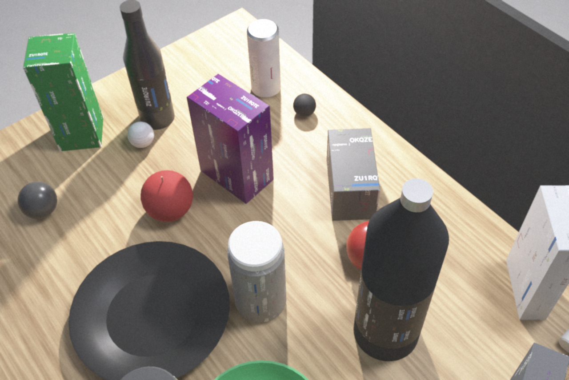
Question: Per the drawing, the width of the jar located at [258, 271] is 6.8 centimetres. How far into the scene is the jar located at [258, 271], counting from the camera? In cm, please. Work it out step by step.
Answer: Real size = 6.8 cm (given)
Endpoints: (230, 273), (285, 270)
Apparent size = sqrt((285 - 230)^2 + (273 - 270)^2) = 55 px
Focal length: about 670 px
Distance from the camera = focal length * real size / apparent size = 670 * 6.8 / 55 = 82.8 cm
